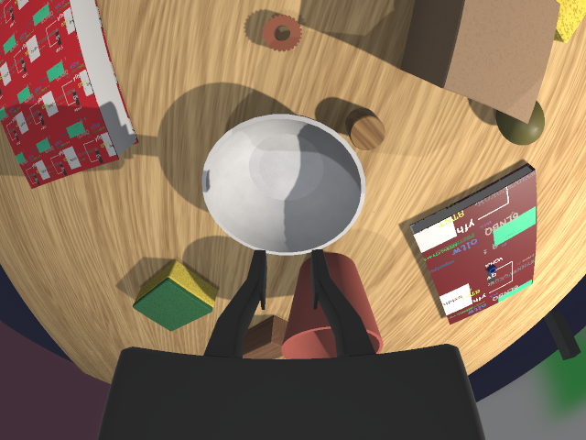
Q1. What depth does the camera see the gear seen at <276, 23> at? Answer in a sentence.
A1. The depth is 14.4 centimetres.

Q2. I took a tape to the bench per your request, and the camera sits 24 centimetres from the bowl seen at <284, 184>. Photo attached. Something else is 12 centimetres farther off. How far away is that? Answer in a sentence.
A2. Going by the figure you gave, it's 36 centimetres.

